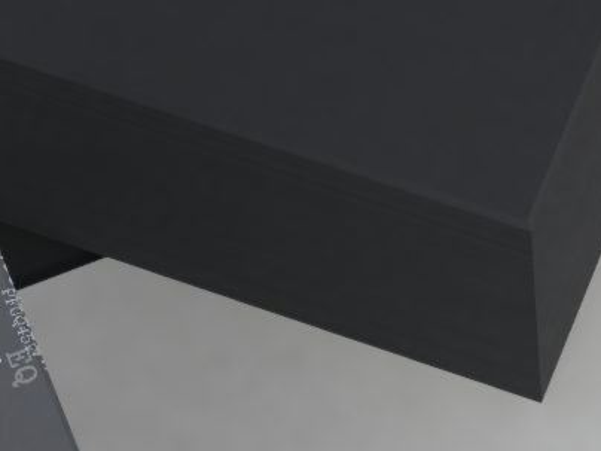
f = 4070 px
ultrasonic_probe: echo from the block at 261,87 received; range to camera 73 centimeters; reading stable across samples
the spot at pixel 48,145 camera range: 76.6 centimeters
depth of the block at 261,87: 73 centimeters
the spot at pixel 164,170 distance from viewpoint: 75.5 centimeters
